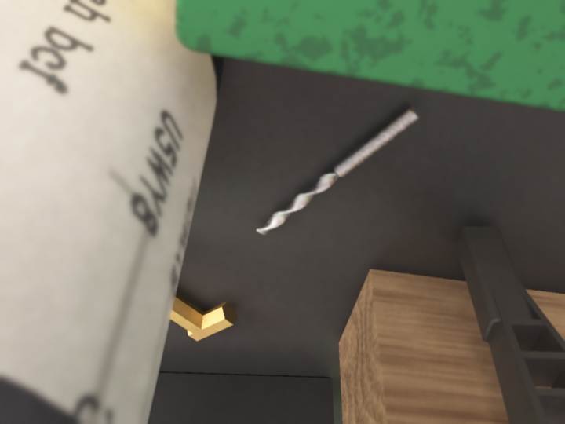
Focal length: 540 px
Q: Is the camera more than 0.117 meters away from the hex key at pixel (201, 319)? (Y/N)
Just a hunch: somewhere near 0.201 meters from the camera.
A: Y
